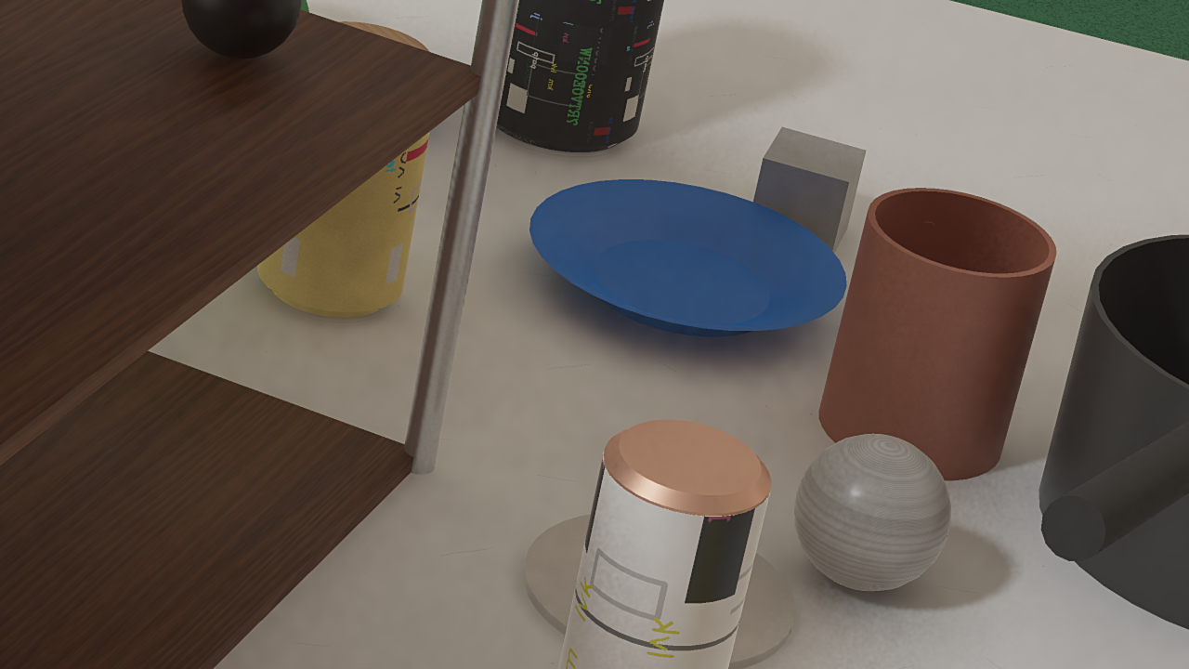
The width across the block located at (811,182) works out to 4.4 centimeters.
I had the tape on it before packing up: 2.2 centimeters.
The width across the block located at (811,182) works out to 2.2 centimeters.
